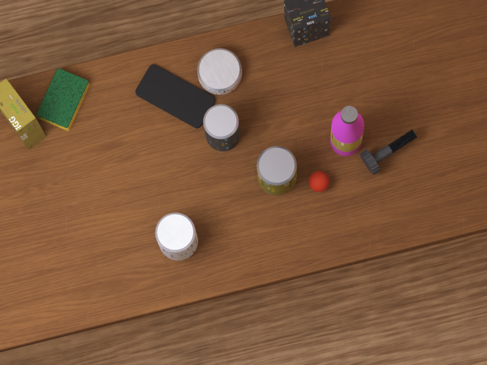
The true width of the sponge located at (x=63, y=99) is 0.2 feet.
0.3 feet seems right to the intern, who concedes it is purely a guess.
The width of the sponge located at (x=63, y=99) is 0.2 feet.
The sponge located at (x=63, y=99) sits 12.8 feet from the camera.
